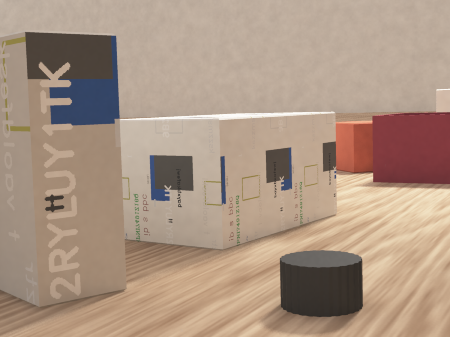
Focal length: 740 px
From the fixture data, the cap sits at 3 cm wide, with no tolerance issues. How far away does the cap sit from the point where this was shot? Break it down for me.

Real size = 3.0 cm, as given
Edge pixels: (280, 284), (362, 283)
Size in pixels = √((362 - 280)² + (284 - 283)²) = 82 px
Distance from the camera = focal length × real size / size in pixels = 740 × 3.0 / 82 = 27.1 cm
